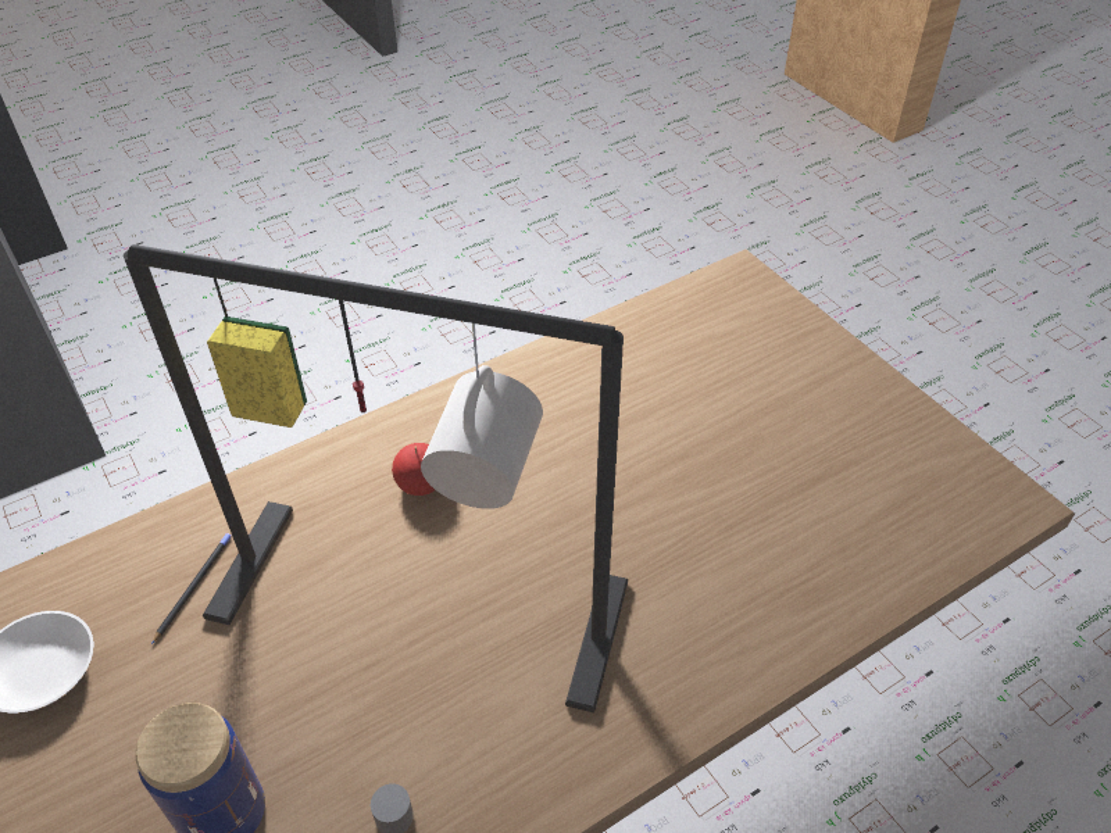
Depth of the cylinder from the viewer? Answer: 93.3 cm
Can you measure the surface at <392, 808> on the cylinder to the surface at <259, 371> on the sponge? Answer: 41.2 cm
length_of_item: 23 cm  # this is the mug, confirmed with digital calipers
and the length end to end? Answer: 23 cm
